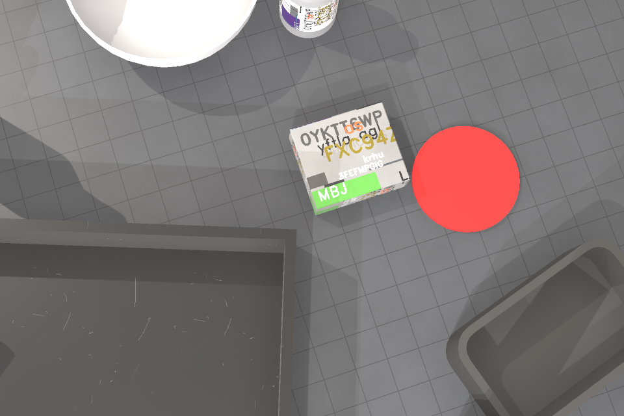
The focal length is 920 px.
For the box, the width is 3.4 in.
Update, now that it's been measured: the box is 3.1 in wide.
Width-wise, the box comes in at 3.1 in.
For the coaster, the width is 3.4 in.
